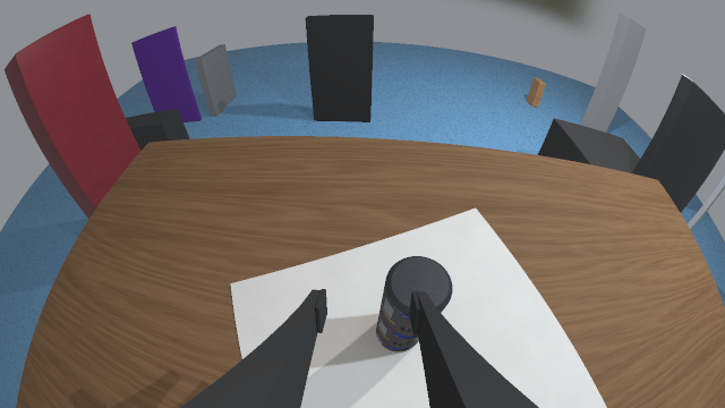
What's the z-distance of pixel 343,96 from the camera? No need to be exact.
183 cm.
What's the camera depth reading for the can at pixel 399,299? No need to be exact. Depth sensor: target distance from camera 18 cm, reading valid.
18 cm.
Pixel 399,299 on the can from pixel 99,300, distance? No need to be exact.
47 cm.
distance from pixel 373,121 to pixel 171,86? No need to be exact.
178 cm.
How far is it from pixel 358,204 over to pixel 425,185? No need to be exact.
12 cm.
